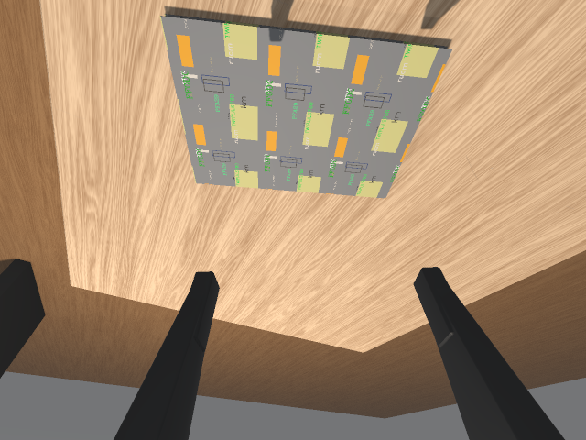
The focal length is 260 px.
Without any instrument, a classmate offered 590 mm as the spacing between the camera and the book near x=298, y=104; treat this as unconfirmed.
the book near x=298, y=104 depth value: 218 mm
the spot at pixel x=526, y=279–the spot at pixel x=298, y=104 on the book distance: 1986 mm
